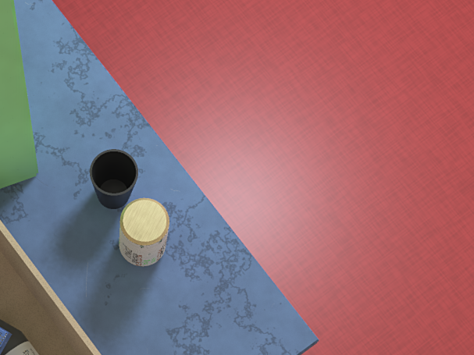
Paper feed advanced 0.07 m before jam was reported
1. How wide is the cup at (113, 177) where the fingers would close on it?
0.06 m
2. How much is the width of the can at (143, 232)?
0.06 m
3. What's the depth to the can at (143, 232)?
1.87 m
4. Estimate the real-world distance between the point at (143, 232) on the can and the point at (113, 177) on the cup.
0.16 m
